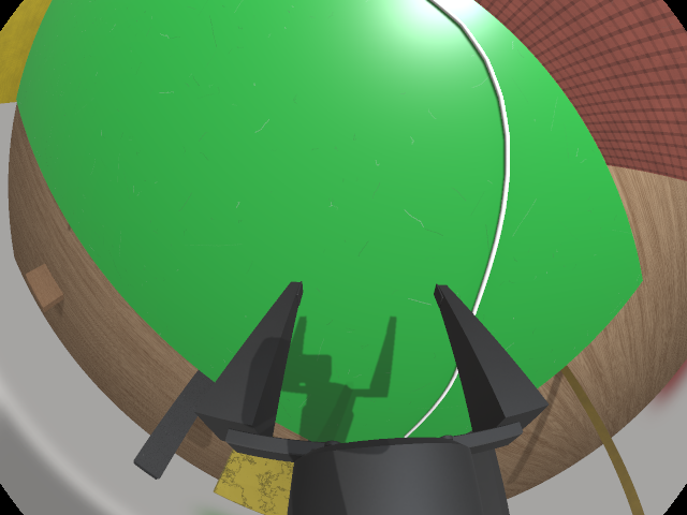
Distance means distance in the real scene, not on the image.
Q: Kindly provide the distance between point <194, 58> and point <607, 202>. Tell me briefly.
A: Estimated: 50 cm.
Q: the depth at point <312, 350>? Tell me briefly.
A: 30 cm from the camera.
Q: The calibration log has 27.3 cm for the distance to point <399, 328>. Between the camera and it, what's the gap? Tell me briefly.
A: According to the information above, 27.3 cm.
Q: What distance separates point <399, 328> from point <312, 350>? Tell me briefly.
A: It comes to 11 cm.
